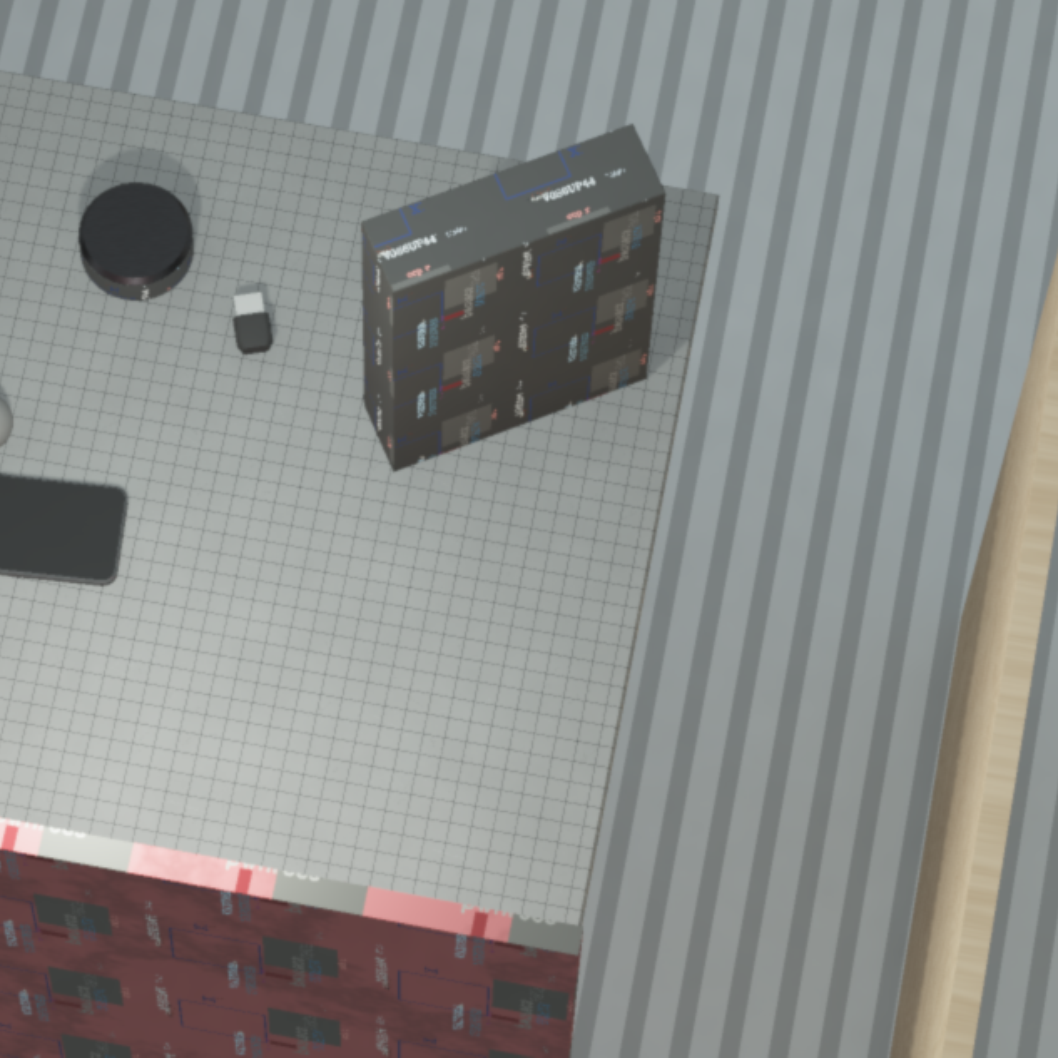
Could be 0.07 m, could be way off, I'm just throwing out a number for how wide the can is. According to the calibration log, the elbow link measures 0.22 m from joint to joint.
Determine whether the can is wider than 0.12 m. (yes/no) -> No.
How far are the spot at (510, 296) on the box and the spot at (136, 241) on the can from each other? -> 0.36 m.
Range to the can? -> 3.85 m.
